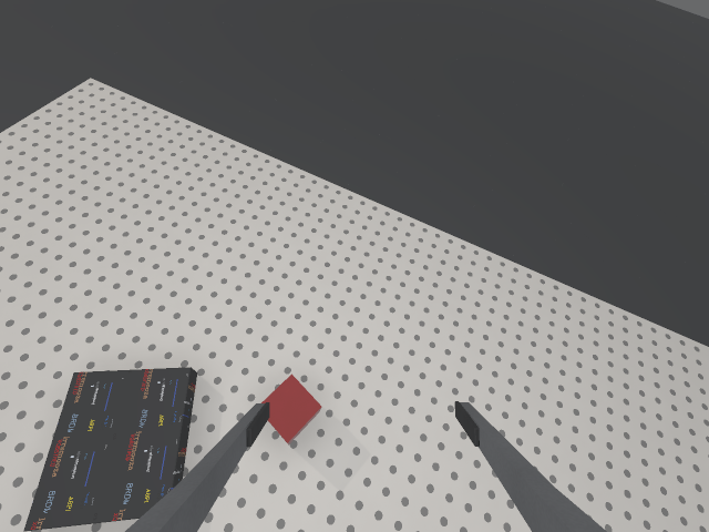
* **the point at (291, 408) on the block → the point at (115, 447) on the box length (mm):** 162
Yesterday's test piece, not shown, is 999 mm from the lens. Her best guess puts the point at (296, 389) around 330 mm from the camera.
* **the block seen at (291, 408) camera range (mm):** 334
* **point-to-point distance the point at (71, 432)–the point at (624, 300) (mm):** 1640
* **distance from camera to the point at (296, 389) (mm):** 344
